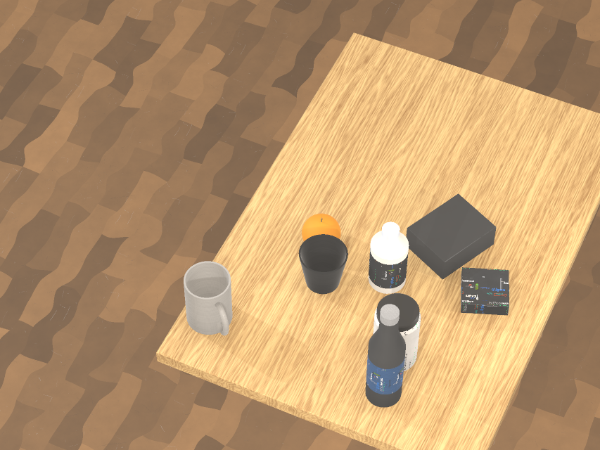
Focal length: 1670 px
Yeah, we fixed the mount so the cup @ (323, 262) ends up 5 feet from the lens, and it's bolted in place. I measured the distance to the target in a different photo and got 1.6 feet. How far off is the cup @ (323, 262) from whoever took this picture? 5 feet.
